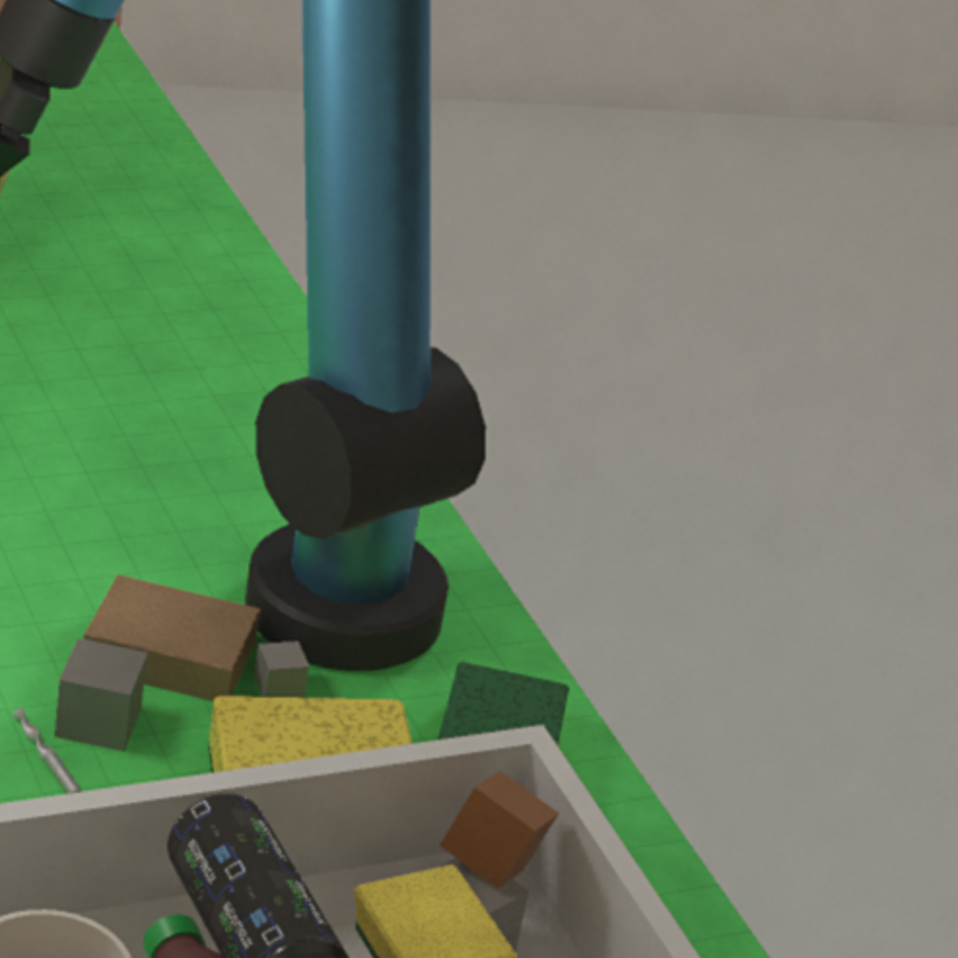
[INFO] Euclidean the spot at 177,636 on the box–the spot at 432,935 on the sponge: 1.1ft
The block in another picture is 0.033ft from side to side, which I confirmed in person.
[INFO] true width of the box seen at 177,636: 0.3ft
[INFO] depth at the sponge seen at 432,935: 4.3ft
